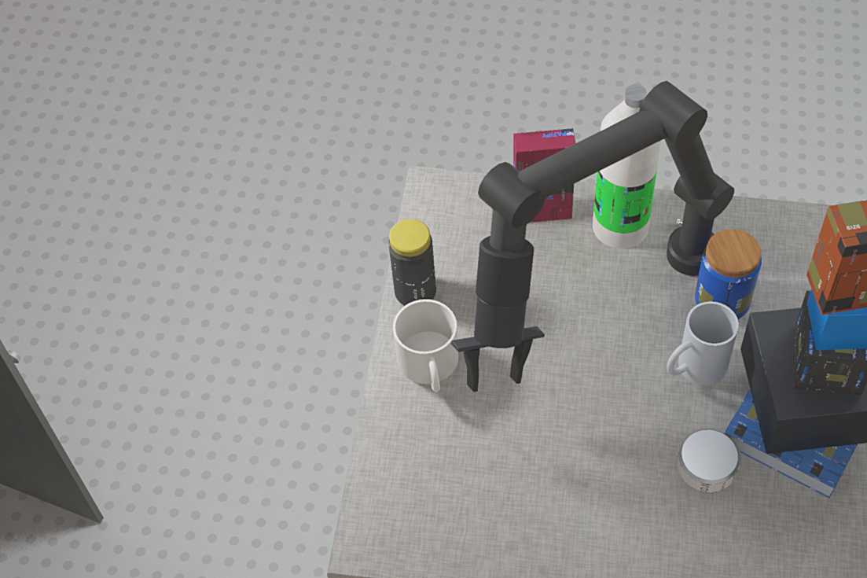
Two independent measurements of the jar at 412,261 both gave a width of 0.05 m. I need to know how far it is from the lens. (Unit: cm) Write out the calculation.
True size: about 5.0 cm (from the question)
Opposite edges: (390, 264), (433, 258)
Apparent size = sqrt((433 - 390)^2 + (264 - 258)^2) = 43 px
Focal length: about 1390 px
Distance = focal length * true size / apparent size = 1390 * 5.0 / 43 = 161.6 cm
